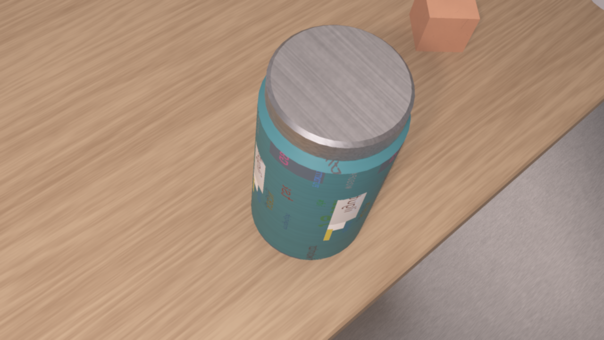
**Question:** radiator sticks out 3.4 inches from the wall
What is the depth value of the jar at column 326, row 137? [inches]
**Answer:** Seen from the camera, the jar at column 326, row 137 lies at a depth of 9.8 inches.

